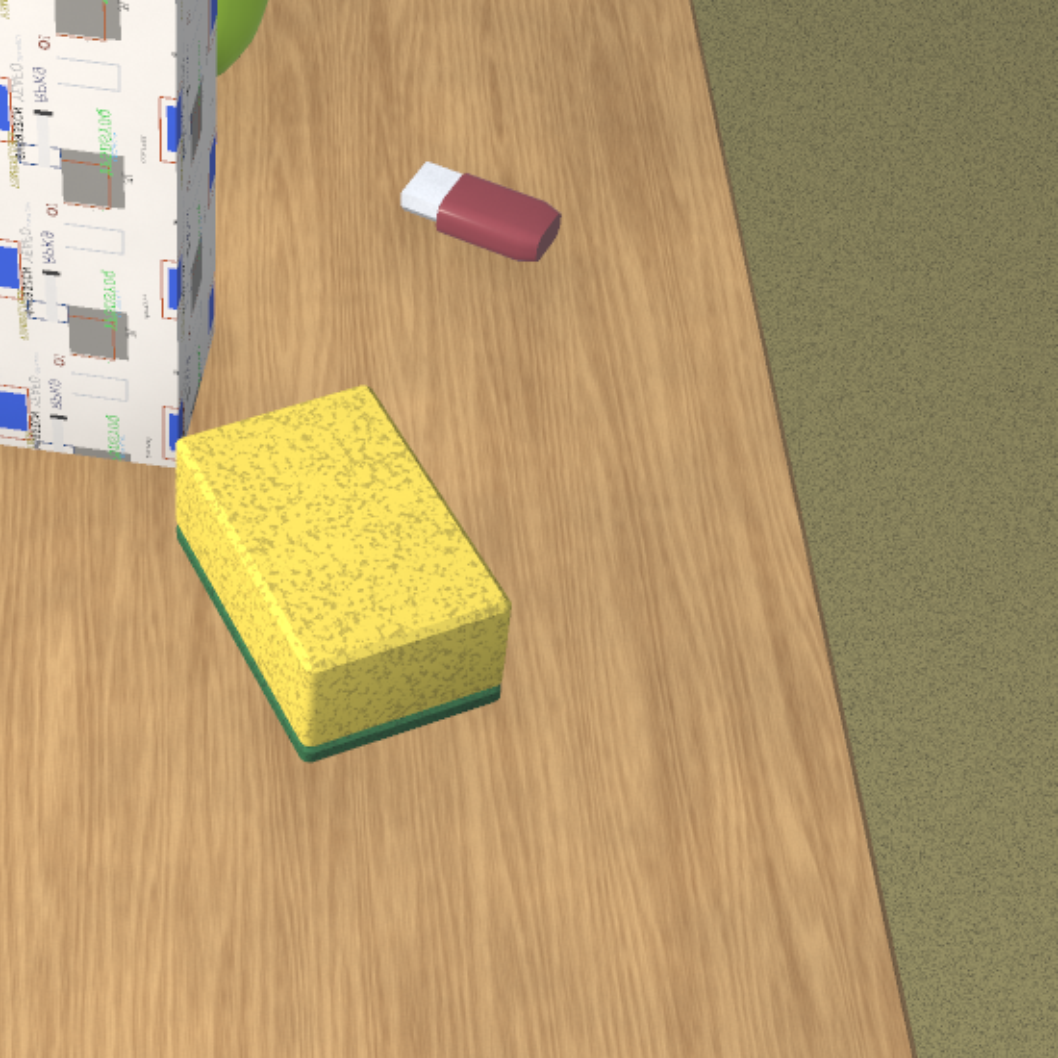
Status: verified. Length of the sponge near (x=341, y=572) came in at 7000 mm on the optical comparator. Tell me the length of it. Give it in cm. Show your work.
7000 mm can't be right, so I'll go by the picture.
Depth ≈ 79.1 cm
Edge pixels: (257, 415), (429, 723)
Apparent size = √((429 − 257)² + (723 − 415)²) = 353 px
Focal length ≈ 2850 px
True size = depth × apparent size ÷ focal length = 79.1 × 353 ÷ 2850 = 9.8 cm
